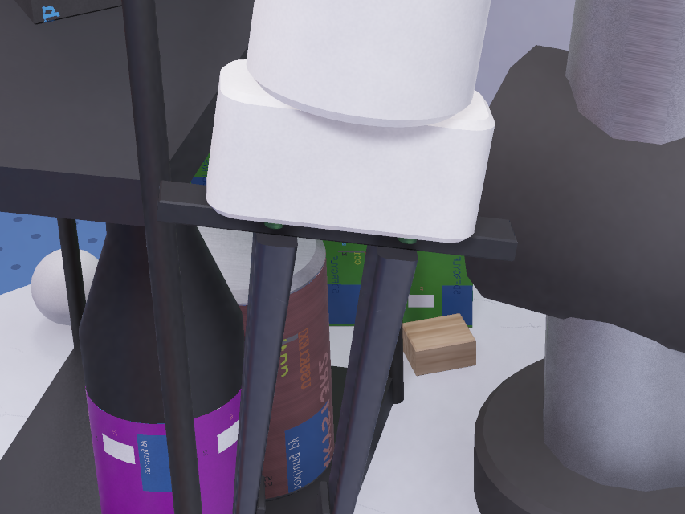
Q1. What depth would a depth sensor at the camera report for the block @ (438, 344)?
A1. 89.4 centimetres from the camera.

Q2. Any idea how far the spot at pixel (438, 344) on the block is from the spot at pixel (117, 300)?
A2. 28.4 centimetres or so.

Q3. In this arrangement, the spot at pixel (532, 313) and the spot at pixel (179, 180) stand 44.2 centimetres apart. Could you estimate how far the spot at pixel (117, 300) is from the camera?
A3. 64.2 centimetres.

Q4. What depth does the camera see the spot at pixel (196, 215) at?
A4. The camera is 46.3 centimetres from the spot at pixel (196, 215).

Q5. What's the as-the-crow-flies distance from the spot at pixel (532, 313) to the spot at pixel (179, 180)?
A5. The stated value is 44.2 centimetres.

